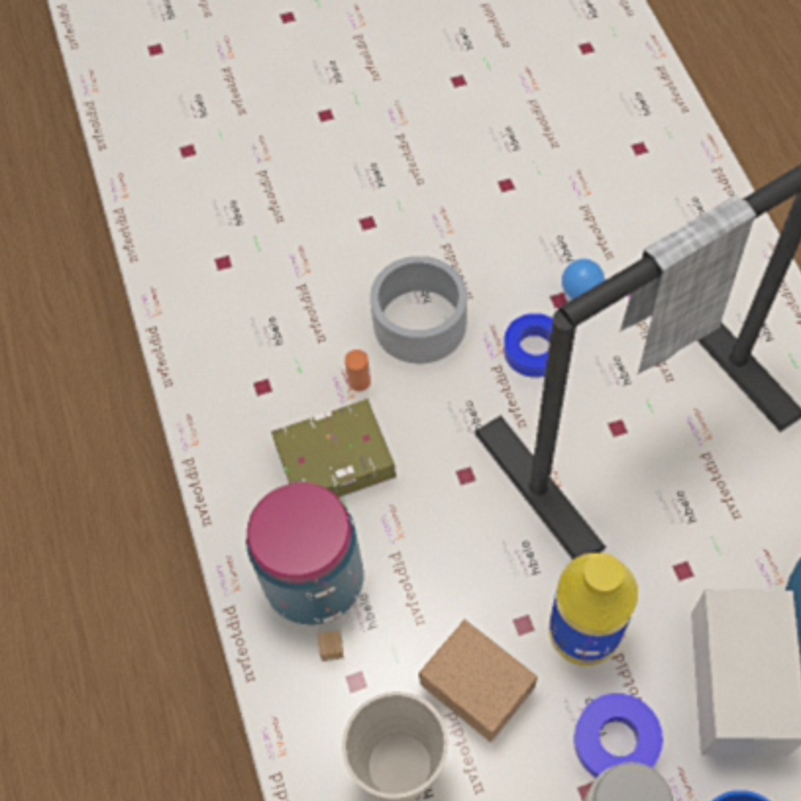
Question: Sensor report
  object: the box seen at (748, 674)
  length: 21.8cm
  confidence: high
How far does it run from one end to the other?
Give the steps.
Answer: True span ≈ 21.8 cm (as stated)
No estimate is needed, so the answer is 21.8 cm.
